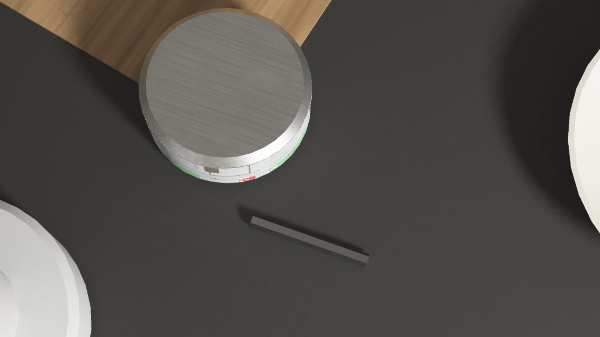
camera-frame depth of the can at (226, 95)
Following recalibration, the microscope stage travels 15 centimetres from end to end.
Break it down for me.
Actual size ≈ 8.4 cm
Edge pixels: (139, 95), (311, 95)
Size in pixels = 311 - 139 = 172 px
Focal length ≈ 920 px
Depth = focal length · actual size / size in pixels = 920 · 8.4 / 172 = 44.9 cm
